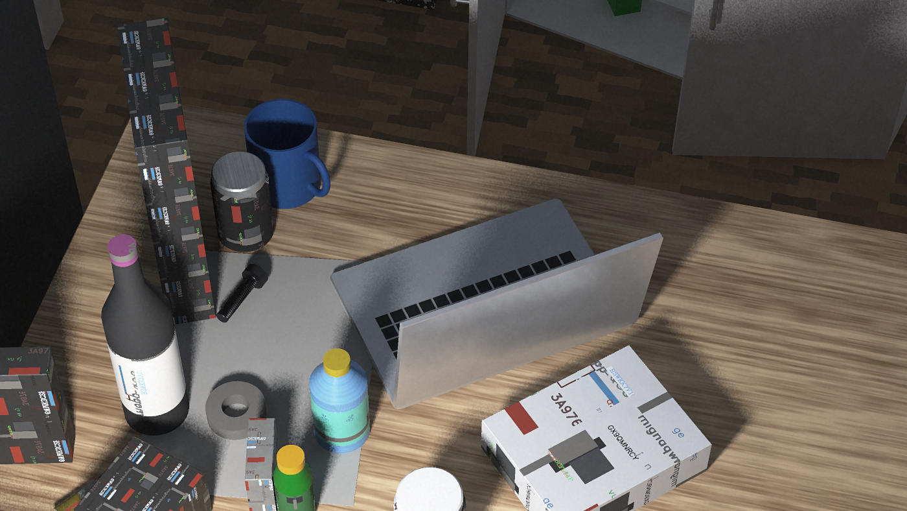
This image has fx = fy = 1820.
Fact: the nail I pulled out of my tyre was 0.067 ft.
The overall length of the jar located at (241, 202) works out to 0.4 ft.
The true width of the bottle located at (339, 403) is 0.2 ft.
